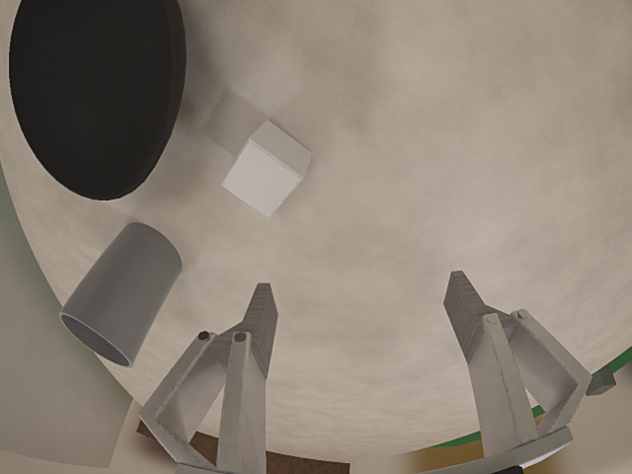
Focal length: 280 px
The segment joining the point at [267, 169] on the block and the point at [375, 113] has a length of 72 mm.
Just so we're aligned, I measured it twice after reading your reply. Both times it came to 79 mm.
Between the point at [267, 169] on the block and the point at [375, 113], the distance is 79 mm.
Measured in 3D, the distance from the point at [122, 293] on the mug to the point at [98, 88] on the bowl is 178 mm.
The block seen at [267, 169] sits 163 mm from the camera.
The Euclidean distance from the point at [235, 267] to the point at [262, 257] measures 36 mm.
